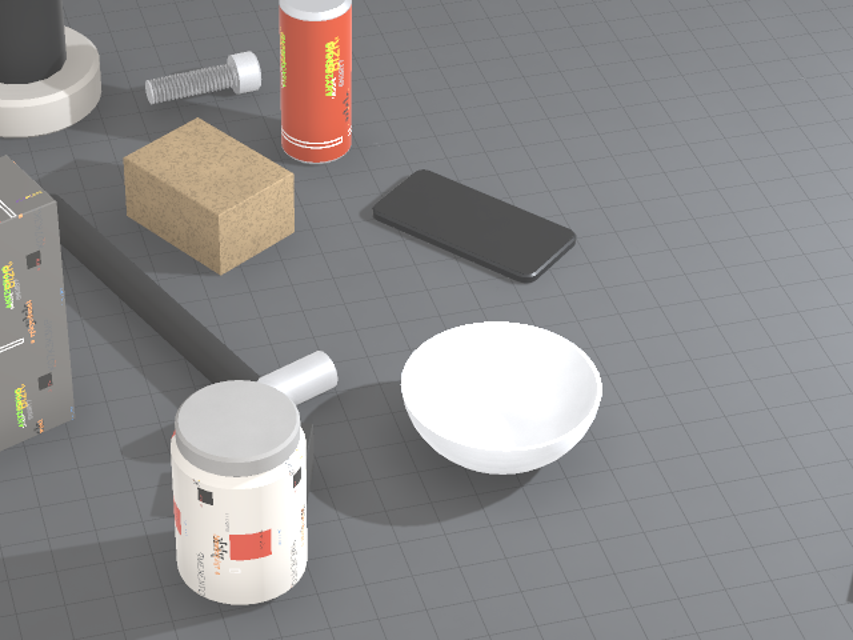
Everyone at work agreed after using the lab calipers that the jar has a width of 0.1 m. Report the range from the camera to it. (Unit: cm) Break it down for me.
True size = 10.0 cm (given)
Edges: (173, 492), (305, 492)
Size in pixels = 305 - 173 = 132 px
Focal length ≈ 2530 px
Distance = focal length × true size / size in pixels = 2530 × 10.0 / 132 = 191.7 cm
